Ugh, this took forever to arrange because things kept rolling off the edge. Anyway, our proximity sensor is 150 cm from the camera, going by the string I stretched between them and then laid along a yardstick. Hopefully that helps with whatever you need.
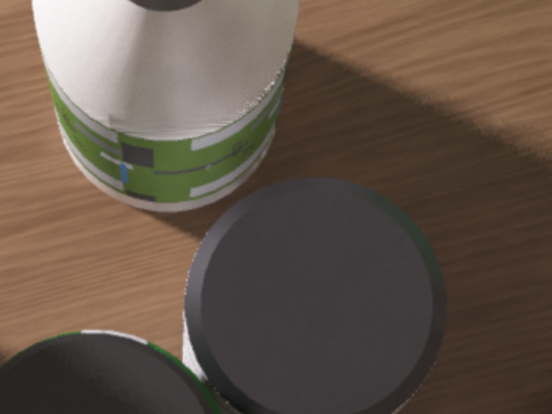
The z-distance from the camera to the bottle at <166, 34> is 58 cm.
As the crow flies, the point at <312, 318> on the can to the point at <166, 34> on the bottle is 8 cm.
